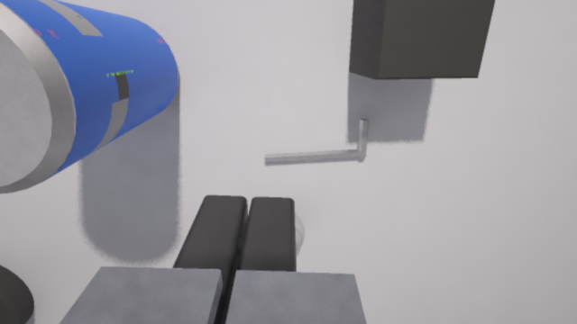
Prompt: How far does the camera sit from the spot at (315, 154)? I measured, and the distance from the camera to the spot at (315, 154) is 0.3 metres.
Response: 0.3 metres

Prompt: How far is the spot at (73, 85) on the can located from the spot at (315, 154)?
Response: 0.215 metres

